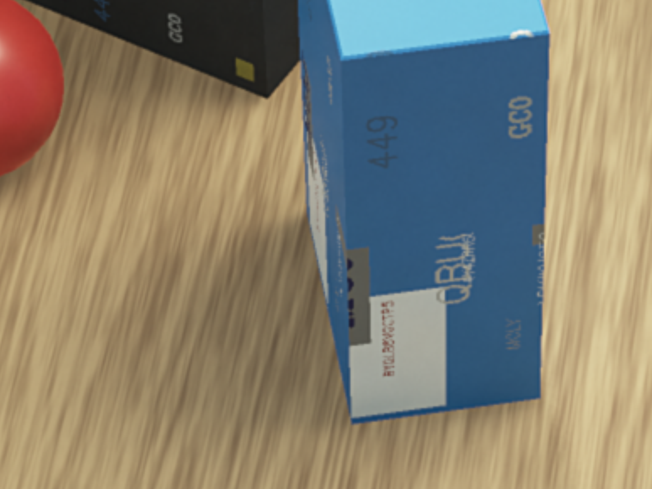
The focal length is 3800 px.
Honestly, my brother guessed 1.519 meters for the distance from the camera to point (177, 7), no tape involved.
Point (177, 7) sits 1.271 meters from the camera.
